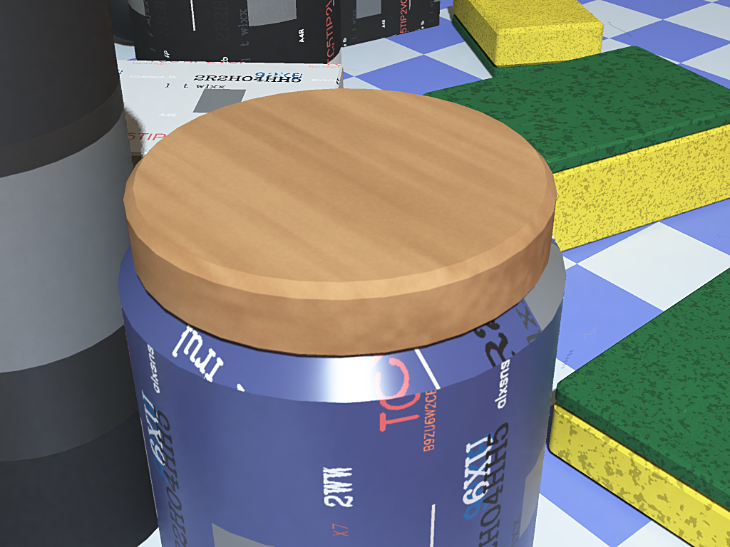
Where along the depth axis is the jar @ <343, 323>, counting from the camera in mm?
161 mm
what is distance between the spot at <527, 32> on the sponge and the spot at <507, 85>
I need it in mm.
110 mm
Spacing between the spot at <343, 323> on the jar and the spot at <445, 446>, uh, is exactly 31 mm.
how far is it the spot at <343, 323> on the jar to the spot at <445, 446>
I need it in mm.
31 mm
